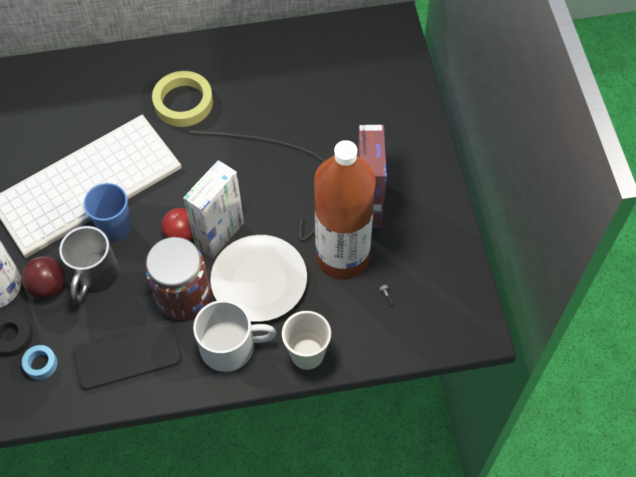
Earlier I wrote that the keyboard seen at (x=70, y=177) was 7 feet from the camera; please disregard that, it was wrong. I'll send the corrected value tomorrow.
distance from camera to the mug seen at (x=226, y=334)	5 feet.
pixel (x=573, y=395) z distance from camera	8 feet.
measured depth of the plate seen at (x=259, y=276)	5 feet.
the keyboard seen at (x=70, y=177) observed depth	5 feet.
